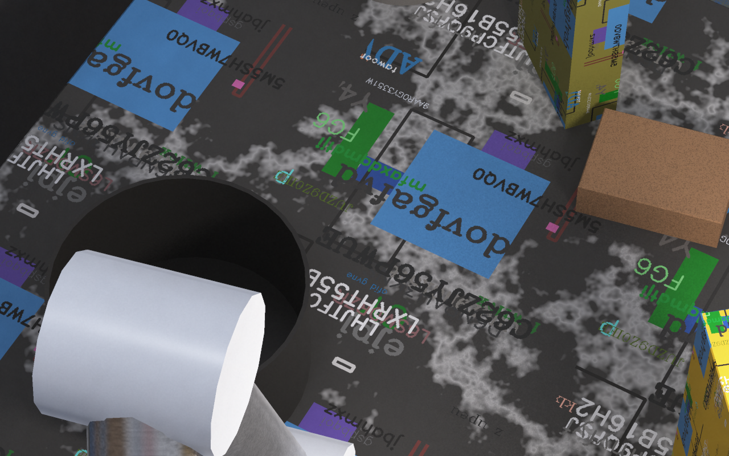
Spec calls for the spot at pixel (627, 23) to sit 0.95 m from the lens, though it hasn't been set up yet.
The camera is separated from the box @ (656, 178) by 1.64 m.
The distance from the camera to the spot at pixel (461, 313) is 1.61 m.
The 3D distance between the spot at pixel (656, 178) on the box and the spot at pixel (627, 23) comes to 0.16 m.
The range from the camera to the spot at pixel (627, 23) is 1.75 m.
